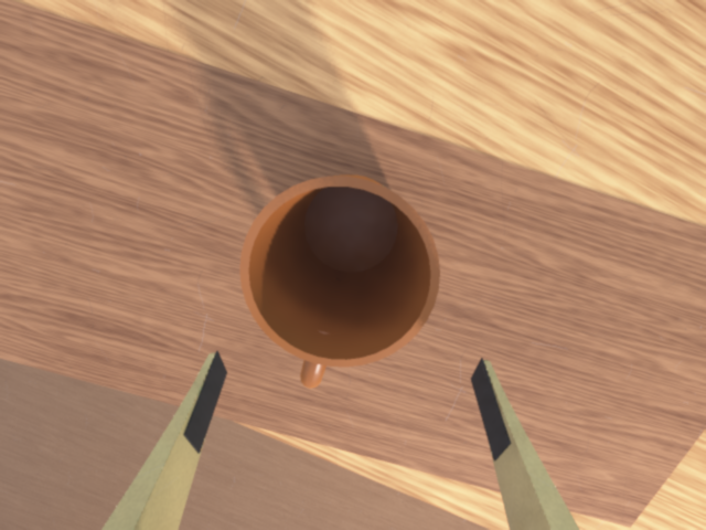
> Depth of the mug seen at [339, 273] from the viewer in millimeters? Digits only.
208
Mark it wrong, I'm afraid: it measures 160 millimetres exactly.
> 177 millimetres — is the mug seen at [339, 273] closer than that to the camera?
yes
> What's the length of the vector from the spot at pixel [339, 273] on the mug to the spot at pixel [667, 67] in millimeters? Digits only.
171
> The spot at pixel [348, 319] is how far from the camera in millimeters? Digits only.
111
